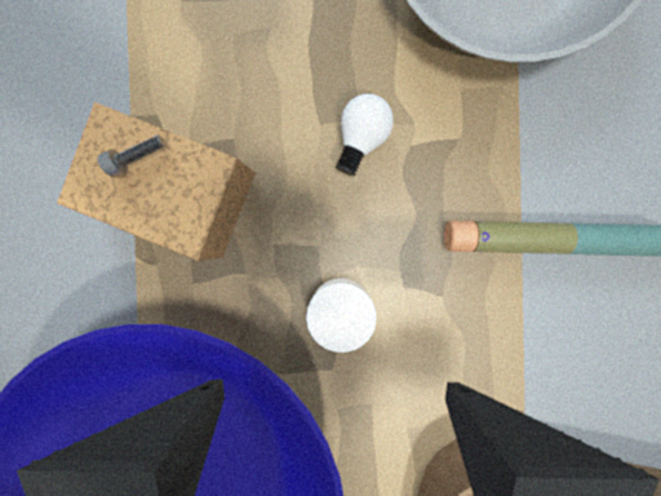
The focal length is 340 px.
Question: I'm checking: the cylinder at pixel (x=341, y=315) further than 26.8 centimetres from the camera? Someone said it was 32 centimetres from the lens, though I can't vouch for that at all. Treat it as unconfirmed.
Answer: Nope.

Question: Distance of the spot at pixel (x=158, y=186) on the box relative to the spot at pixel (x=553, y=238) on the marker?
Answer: Approx. 19.2 centimetres.

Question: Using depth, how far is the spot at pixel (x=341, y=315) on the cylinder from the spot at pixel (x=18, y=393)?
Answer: Approx. 14.7 centimetres.

